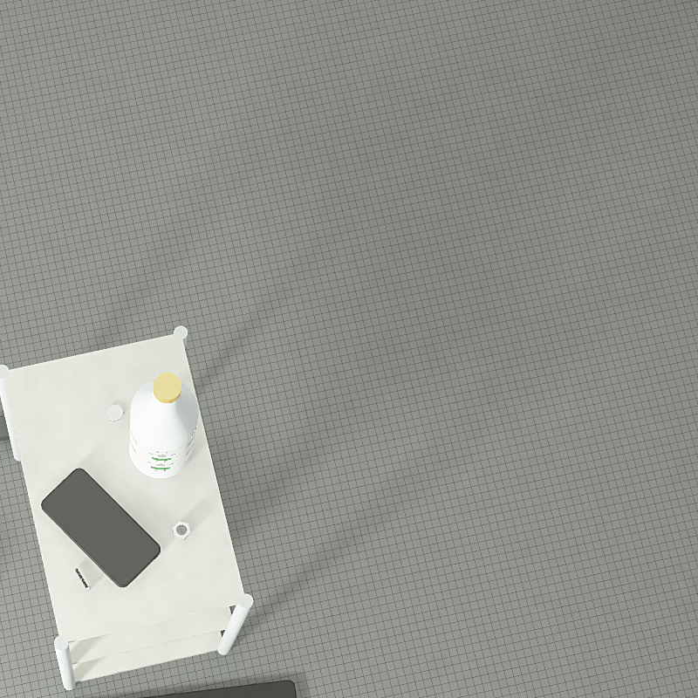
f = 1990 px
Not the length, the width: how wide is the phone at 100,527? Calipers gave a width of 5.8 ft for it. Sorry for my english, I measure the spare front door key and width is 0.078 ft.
I think there's been a mix-up: it looks like 0.2 ft, not 5.8 ft.

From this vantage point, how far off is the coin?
About 7.9 ft.

